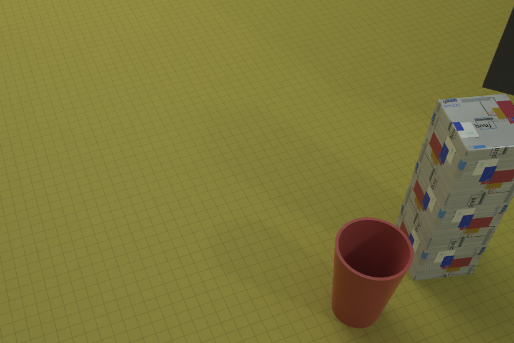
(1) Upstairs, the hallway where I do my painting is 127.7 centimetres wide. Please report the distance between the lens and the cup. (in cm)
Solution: 61.5 centimetres, roughly.
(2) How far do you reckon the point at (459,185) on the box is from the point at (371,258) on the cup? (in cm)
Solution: They're about 11.7 centimetres apart.
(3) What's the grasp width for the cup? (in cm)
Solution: The cup: about 6.3 centimetres.
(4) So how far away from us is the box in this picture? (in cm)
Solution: I'd say 54.8 centimetres.
